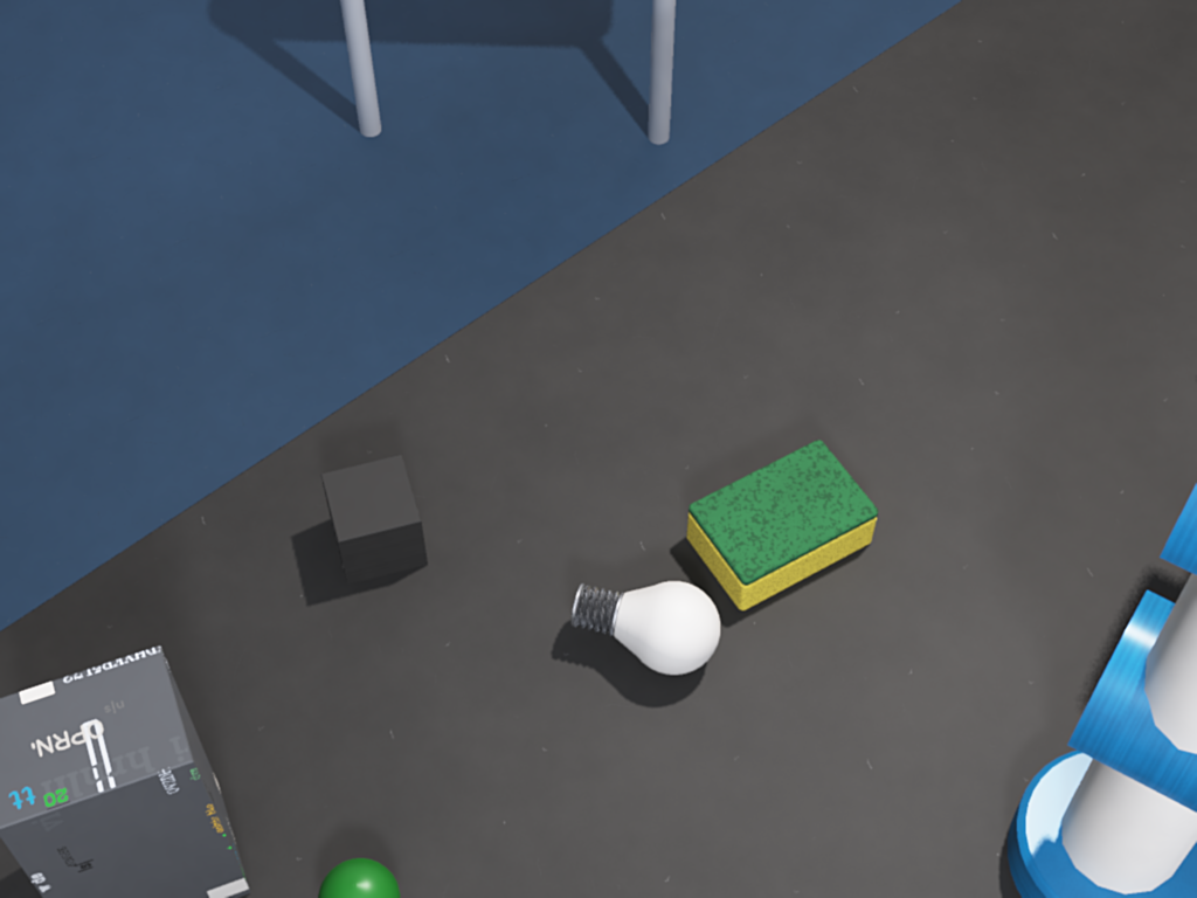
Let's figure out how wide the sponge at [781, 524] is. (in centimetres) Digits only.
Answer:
6.9
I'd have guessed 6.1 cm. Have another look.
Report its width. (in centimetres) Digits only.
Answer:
6.9
